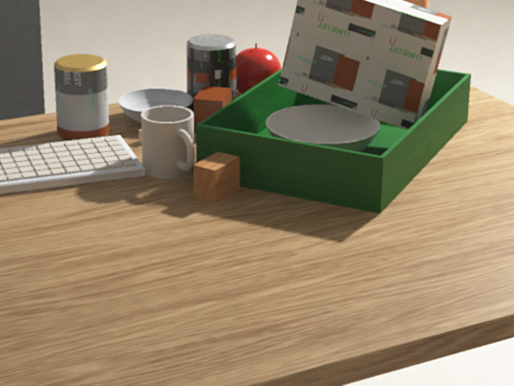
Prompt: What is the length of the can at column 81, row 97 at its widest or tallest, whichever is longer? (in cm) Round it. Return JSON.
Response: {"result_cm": 12}

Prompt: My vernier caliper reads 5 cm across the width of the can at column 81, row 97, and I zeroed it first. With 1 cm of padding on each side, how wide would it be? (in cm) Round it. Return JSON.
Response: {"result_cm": 7}

